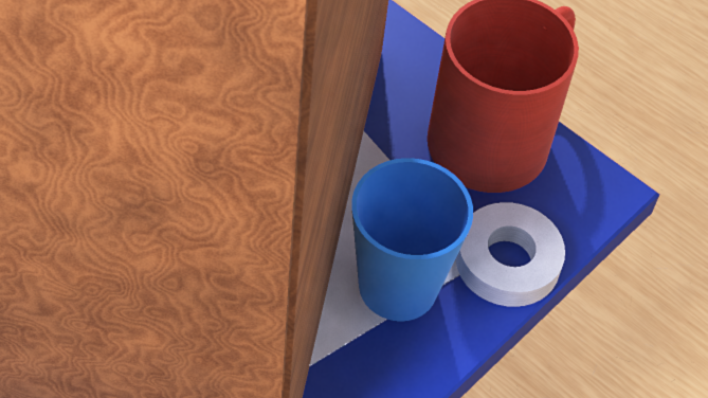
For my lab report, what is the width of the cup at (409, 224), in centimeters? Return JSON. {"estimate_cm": 7}
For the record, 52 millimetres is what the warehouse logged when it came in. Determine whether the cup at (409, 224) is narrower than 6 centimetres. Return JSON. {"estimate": true}
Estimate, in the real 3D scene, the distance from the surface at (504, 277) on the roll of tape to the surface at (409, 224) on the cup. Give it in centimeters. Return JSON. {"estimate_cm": 5.2}
